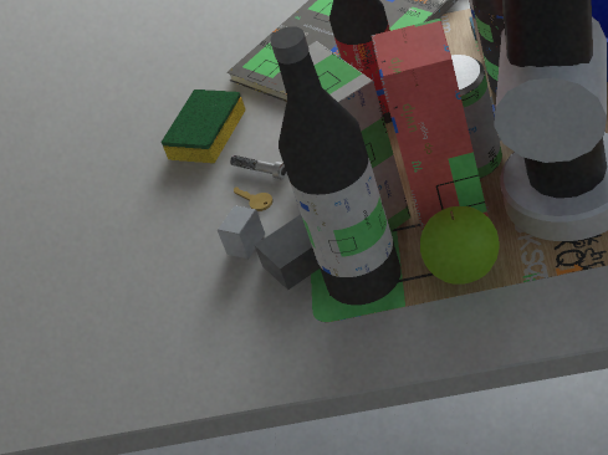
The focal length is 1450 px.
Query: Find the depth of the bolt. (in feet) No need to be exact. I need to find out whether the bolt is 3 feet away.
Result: 5
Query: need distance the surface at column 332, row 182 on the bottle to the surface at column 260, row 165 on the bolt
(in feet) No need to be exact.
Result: 1
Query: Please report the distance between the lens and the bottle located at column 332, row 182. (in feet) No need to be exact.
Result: 4
